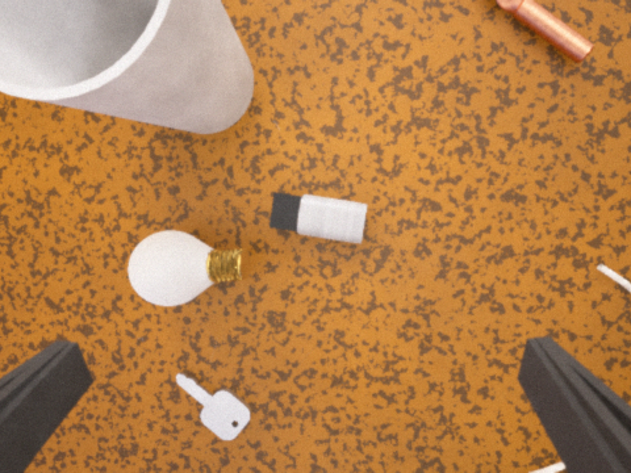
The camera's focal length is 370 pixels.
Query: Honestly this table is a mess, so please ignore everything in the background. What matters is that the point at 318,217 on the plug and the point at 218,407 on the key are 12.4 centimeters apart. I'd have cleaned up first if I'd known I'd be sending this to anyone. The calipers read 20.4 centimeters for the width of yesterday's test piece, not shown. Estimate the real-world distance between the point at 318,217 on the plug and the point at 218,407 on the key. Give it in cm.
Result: 12.4 centimeters
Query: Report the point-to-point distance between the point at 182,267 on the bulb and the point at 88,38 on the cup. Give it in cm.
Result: Roughly 10.6 centimeters
